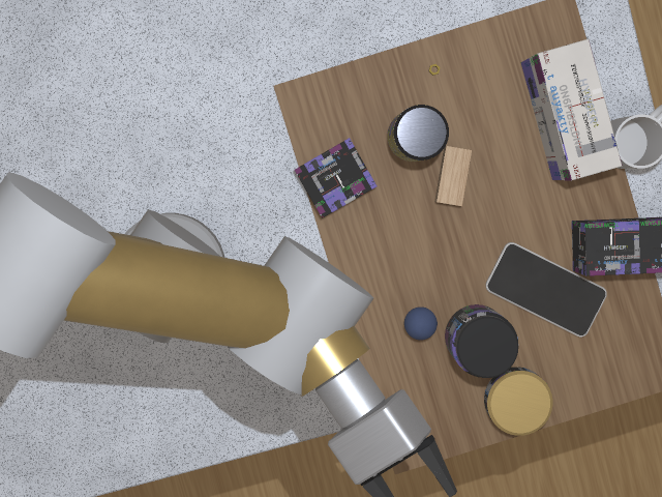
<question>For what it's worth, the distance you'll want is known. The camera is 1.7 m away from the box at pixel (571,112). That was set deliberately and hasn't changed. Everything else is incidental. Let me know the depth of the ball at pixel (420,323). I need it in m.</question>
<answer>1.8 m.</answer>
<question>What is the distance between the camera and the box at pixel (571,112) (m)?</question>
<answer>1.7 m.</answer>
